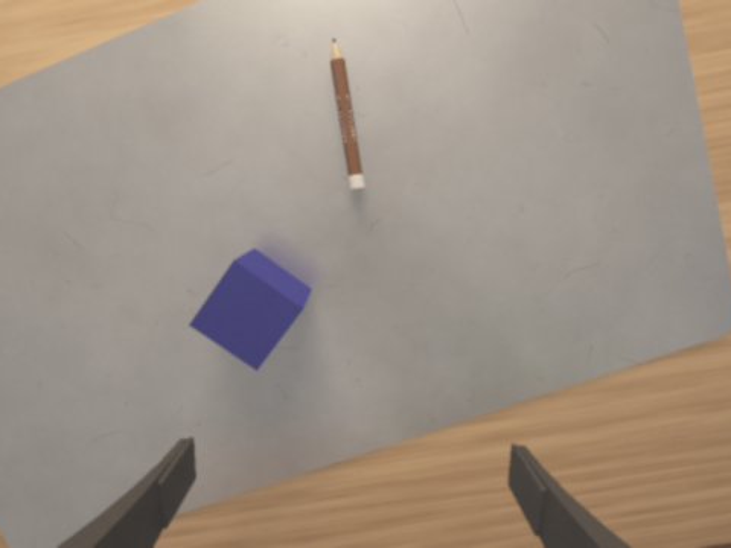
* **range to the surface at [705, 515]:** 13 inches
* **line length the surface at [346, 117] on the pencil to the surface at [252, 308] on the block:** 5 inches
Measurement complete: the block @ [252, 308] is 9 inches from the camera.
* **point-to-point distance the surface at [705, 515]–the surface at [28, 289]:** 21 inches
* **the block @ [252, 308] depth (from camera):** 9 inches
